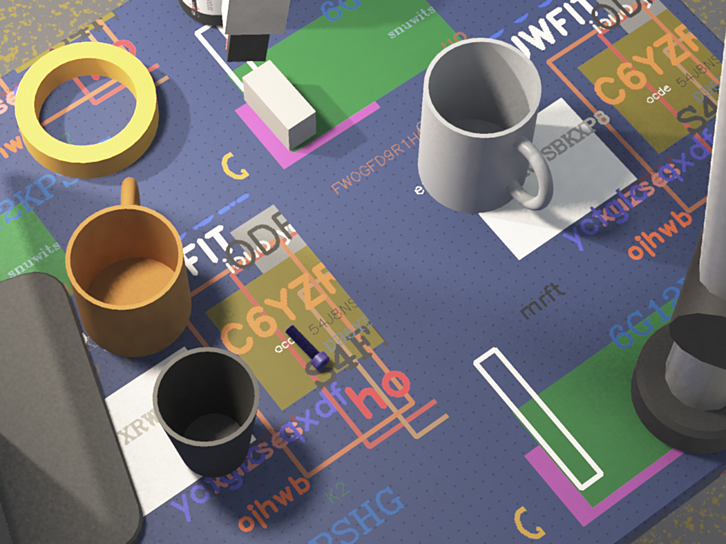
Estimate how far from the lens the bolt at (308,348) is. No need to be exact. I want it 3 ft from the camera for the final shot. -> 4 ft
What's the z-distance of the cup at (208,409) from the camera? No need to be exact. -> 4 ft
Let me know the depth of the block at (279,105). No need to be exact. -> 4 ft
